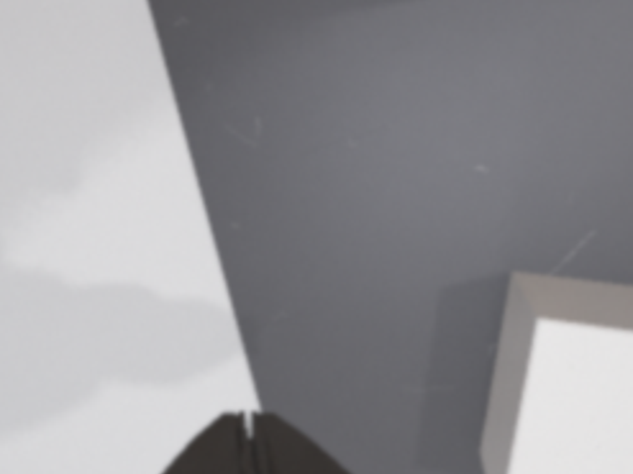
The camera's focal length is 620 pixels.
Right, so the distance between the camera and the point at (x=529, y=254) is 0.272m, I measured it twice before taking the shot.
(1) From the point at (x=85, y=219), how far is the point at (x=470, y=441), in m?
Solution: 0.208
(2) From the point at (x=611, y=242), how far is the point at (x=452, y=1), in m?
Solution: 0.113
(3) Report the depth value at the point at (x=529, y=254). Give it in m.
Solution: 0.272
